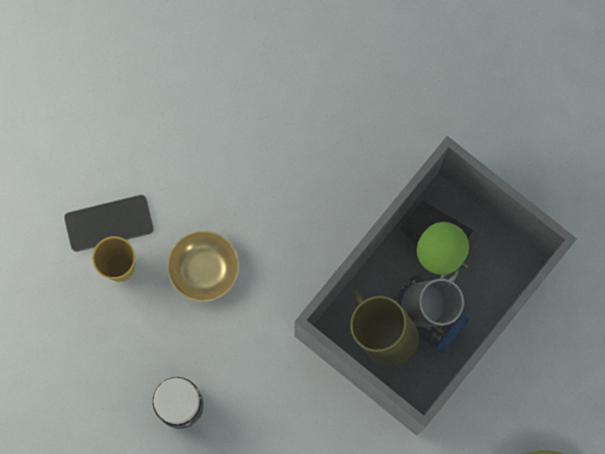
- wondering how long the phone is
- 0.14 metres
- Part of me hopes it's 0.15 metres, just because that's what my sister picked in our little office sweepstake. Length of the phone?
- 0.14 metres
